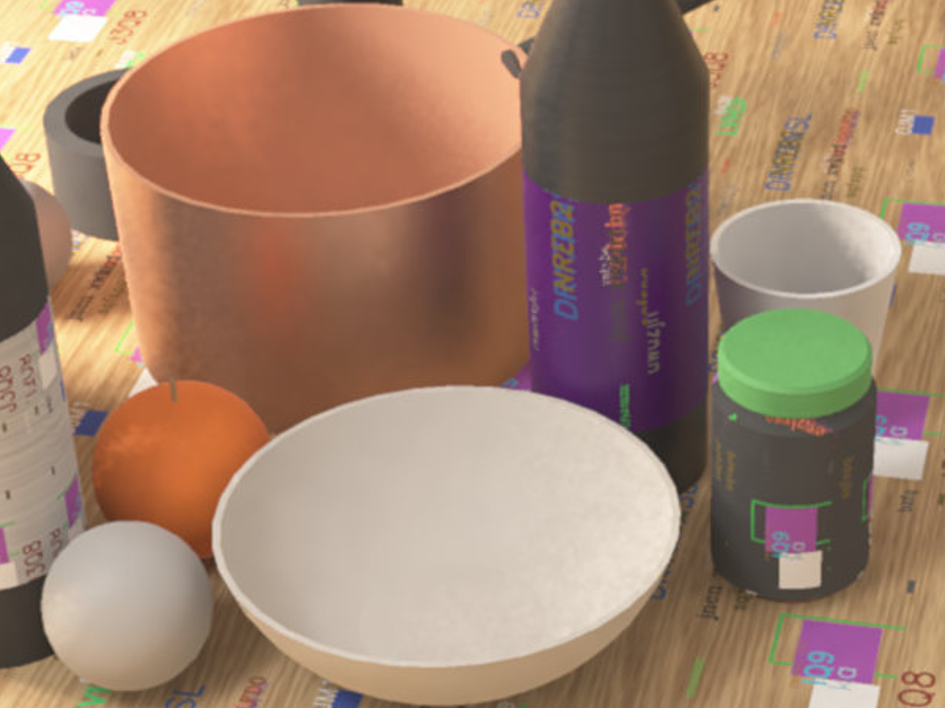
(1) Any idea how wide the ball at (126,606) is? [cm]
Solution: Close to 6.5 cm.
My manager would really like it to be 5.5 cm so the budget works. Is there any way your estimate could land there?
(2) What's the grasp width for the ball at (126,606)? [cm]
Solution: 6.5 cm
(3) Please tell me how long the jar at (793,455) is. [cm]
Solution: Looks like 11.7 cm.
